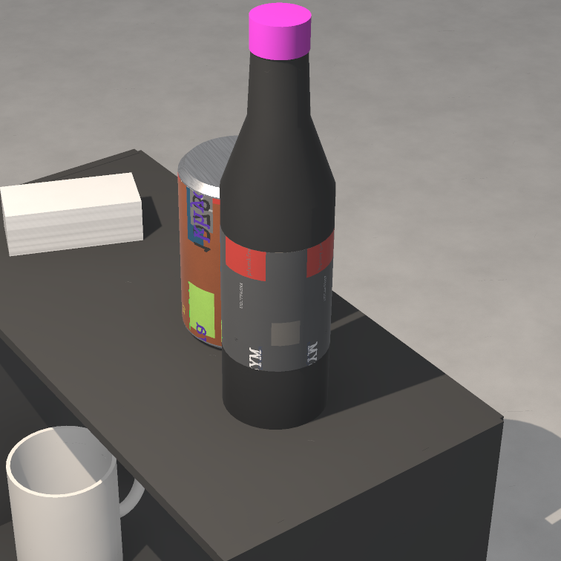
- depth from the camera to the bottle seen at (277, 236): 0.7 meters.
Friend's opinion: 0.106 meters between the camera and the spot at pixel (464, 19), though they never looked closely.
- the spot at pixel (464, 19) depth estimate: 2.037 meters.
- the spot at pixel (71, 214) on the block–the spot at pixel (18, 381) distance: 0.21 meters.
